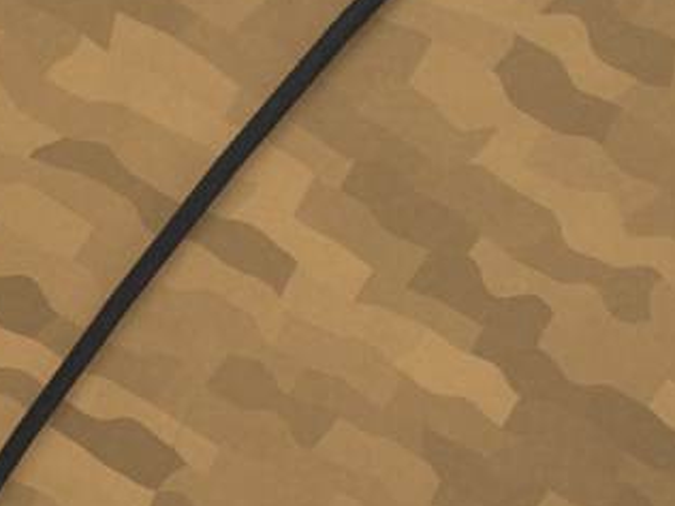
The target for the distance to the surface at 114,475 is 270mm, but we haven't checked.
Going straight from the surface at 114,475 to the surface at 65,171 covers 71mm.
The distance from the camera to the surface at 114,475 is 215mm.
